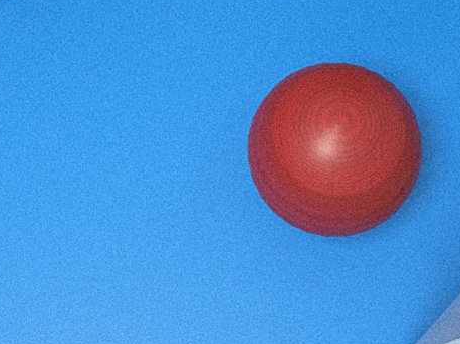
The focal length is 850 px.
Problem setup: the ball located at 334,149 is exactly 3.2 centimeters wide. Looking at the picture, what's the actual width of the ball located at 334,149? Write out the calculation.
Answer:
Actual size = 3.2 cm, as given
There's nothing to calculate: the width is 3.2 cm.
